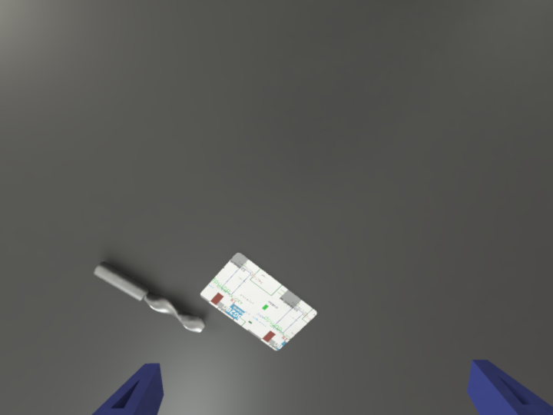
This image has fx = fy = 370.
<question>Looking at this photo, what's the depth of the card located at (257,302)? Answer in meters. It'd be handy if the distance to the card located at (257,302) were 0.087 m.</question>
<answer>0.313 m</answer>
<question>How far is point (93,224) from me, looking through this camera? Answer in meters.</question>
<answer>0.298 m</answer>
